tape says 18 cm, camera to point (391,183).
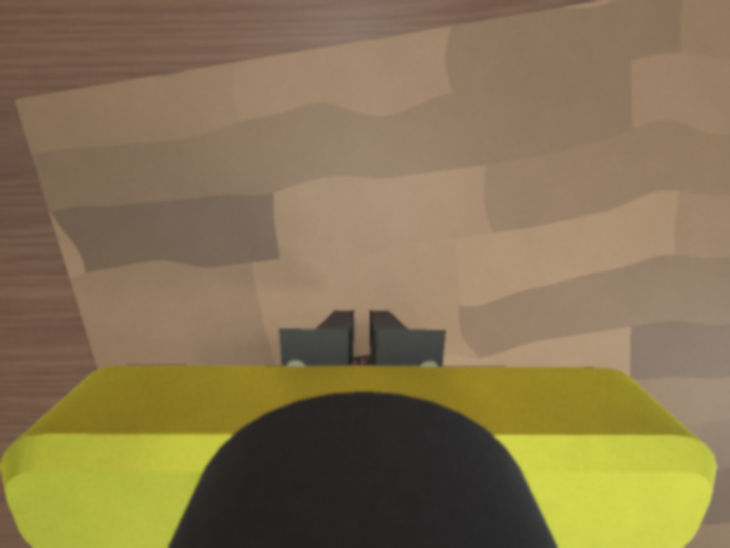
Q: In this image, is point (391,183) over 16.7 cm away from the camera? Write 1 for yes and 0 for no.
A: 1
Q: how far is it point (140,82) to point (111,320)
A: approximately 11.3 cm
